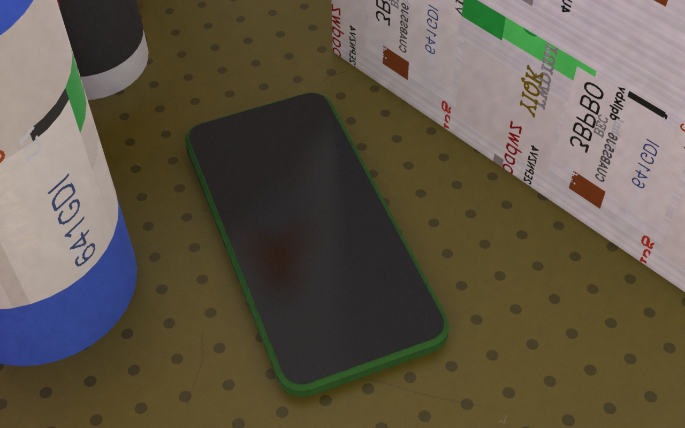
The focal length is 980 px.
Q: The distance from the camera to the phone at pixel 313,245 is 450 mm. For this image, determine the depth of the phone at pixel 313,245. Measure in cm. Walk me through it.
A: Distance = 45.0 cm (your figure)
Answer: 45.0 cm
